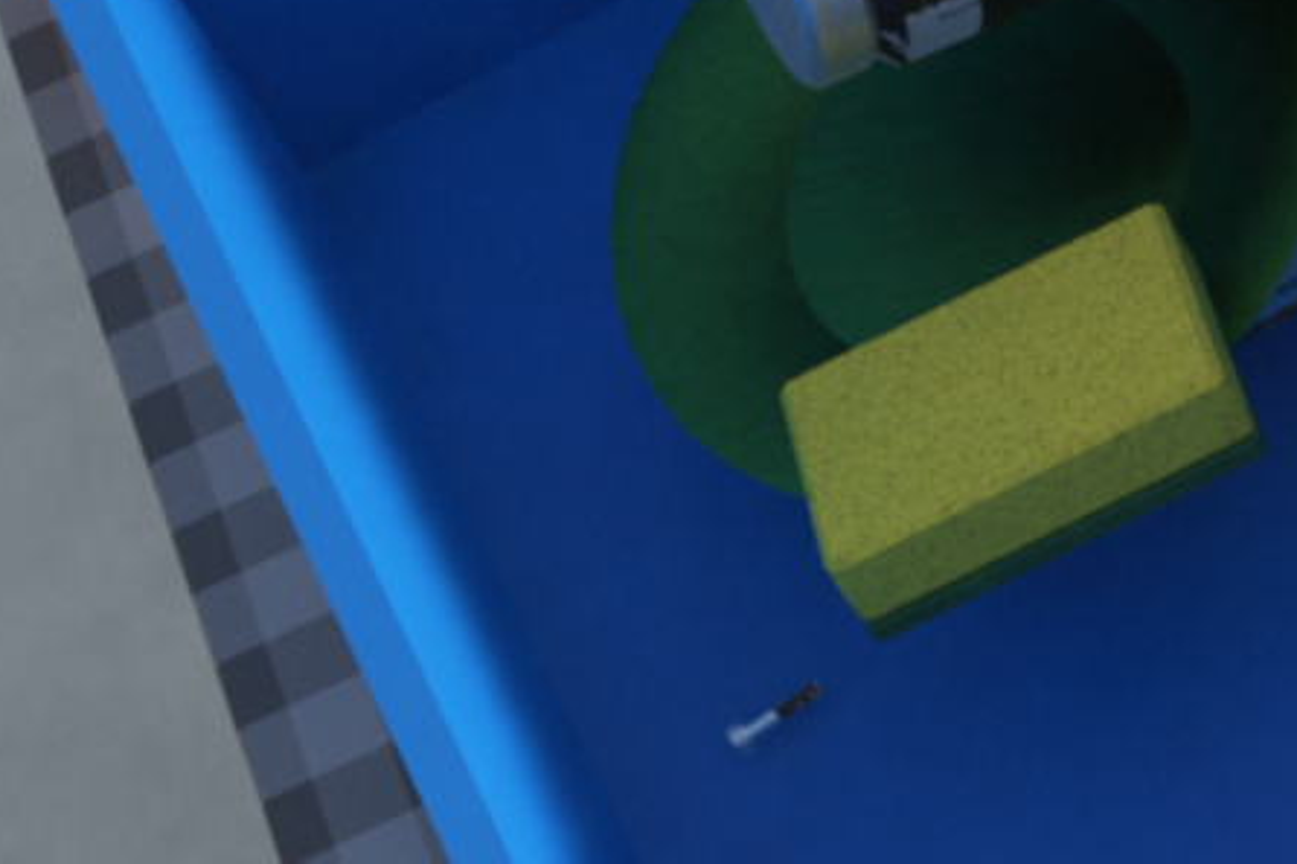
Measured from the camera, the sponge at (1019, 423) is 1033 millimetres away.
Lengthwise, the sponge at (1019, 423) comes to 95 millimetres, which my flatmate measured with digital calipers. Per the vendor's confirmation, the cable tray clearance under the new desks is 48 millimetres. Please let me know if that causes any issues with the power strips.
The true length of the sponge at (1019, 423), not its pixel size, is 95 millimetres.
